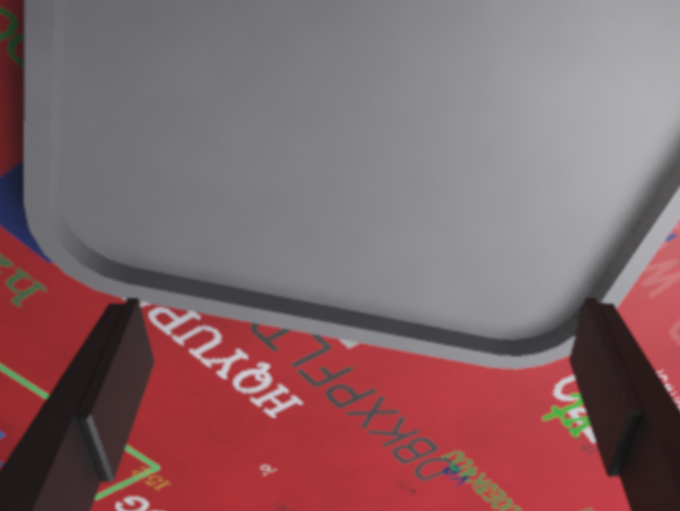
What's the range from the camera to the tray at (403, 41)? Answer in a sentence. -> Seen from the camera, the tray at (403, 41) lies at a depth of 0.188 m.
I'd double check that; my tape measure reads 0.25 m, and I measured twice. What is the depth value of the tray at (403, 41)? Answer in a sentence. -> The tray at (403, 41) sits 0.25 m from the camera.
